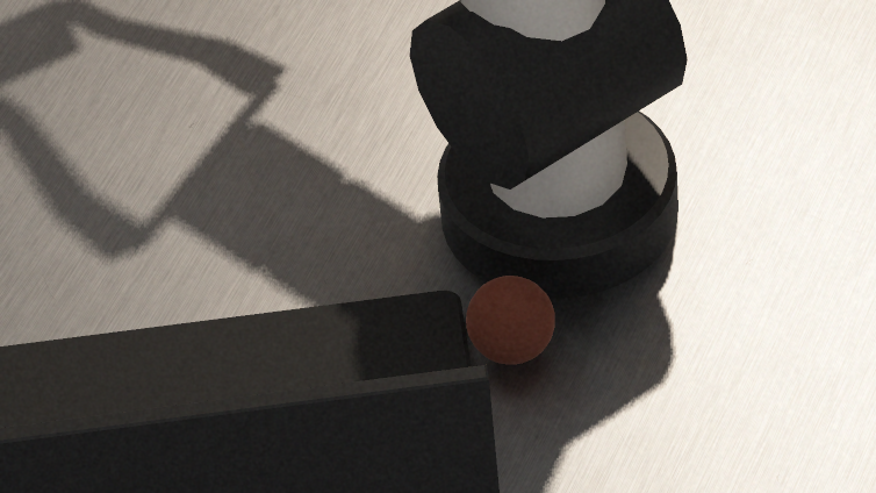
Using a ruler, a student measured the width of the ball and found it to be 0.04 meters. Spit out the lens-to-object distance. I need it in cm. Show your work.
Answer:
True size = 4.0 cm (from the question)
Edge pixels: (479, 288), (542, 352)
Apparent size = √((542 - 479)² + (352 - 288)²) = 90 px
Focal length ≈ 3770 px
Distance = focal length · true size / apparent size = 3770 · 4.0 / 90 = 167.6 cm
